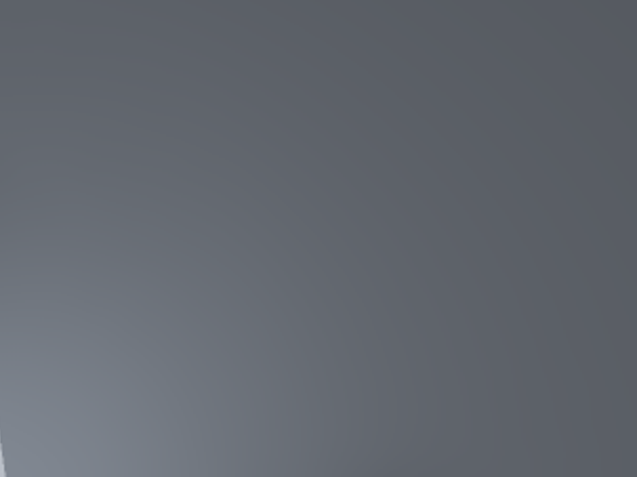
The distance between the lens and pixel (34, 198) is 5.9 inches.
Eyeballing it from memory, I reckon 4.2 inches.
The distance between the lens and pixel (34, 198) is 5.9 inches.
